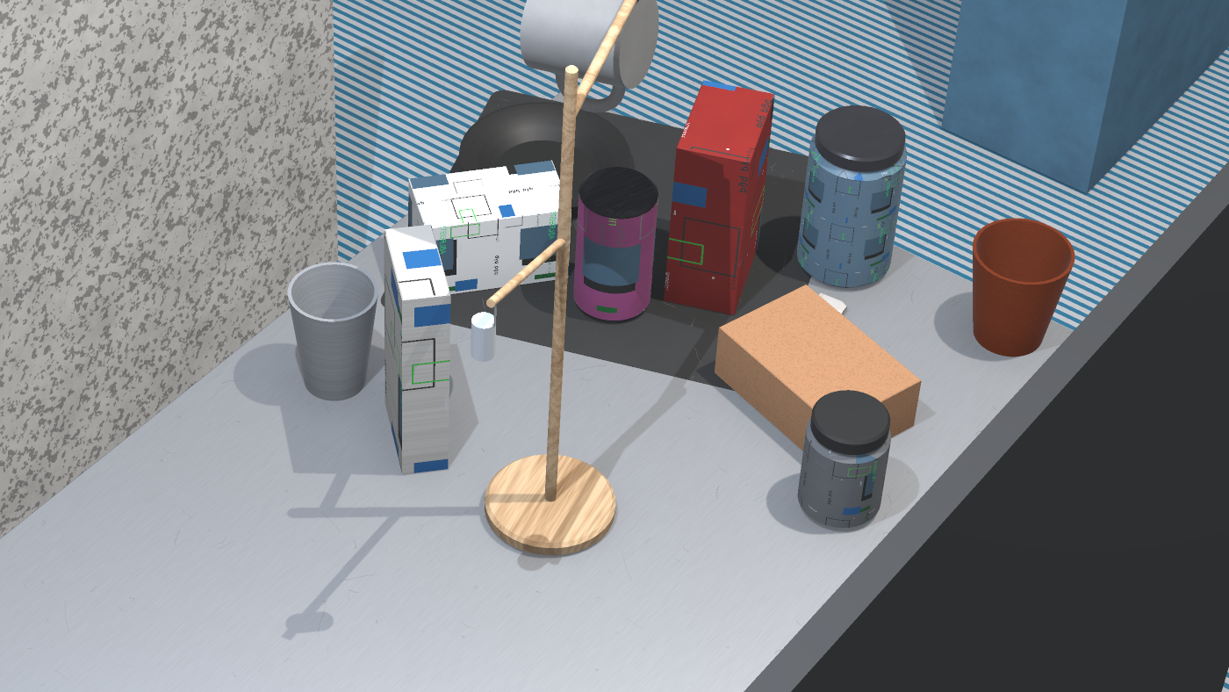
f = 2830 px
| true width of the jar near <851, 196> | 8 centimeters |
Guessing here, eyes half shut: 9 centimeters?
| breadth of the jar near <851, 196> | 8 centimeters |
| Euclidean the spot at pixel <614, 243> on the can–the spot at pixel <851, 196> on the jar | 21 centimeters |
